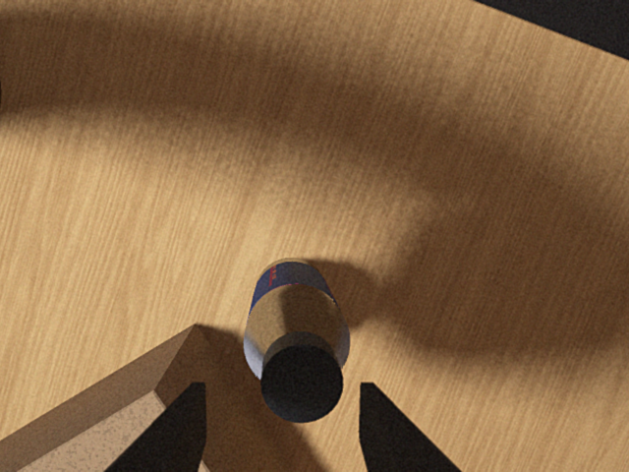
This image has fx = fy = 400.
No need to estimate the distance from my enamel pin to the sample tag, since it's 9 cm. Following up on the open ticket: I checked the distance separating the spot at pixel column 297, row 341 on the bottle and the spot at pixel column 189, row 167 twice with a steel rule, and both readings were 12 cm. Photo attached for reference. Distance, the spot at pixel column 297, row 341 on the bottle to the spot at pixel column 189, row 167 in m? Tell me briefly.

According to the information above, 0.12 m.

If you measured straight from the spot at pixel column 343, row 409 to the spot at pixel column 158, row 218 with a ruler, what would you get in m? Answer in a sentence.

I get 0.141 m.

